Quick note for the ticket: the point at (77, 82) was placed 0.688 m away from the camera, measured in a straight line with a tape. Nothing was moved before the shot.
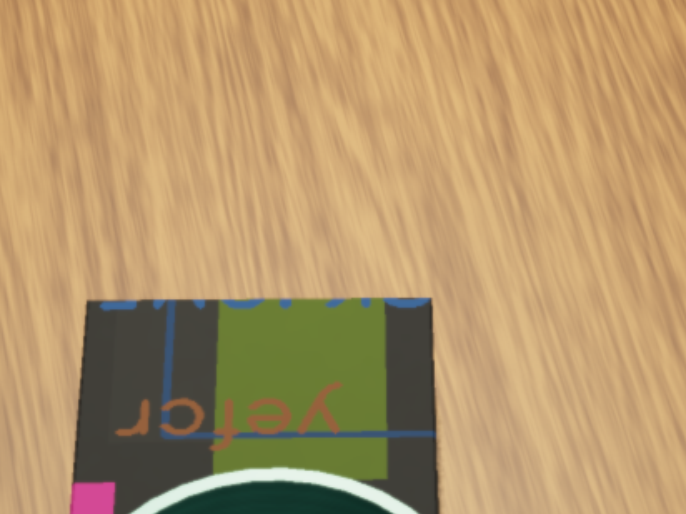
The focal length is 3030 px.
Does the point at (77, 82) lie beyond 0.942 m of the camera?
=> no
